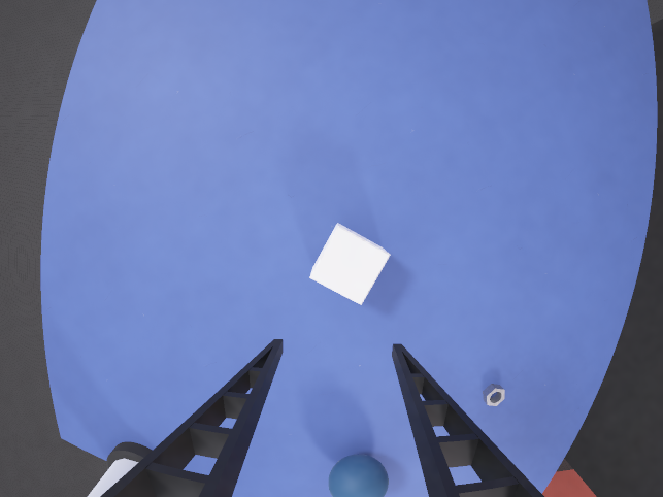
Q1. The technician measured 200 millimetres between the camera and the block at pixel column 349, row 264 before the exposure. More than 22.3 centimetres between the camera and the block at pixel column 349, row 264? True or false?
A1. False.

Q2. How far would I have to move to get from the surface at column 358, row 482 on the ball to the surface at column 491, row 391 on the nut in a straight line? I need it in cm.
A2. Around 12.6 centimetres.

